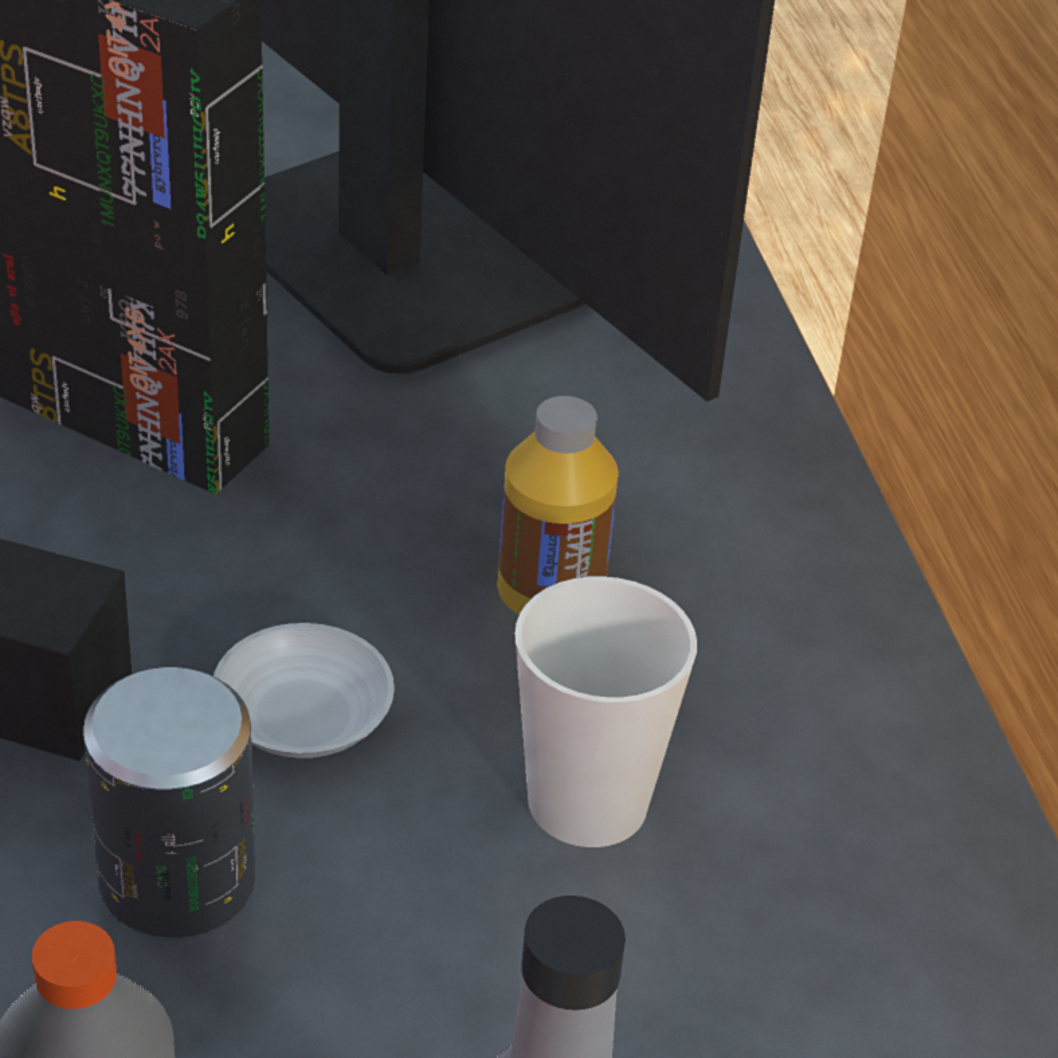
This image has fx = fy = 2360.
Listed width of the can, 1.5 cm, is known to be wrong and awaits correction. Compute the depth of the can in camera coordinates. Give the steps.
Real span ≈ 7.2 cm
Endpoints: (91, 806), (253, 799)
Span in the image = √((253 − 91)² + (806 − 799)²) = 162 px
Distance = focal length × real span ÷ span in the image = 2360 × 7.2 ÷ 162 = 104.9 cm
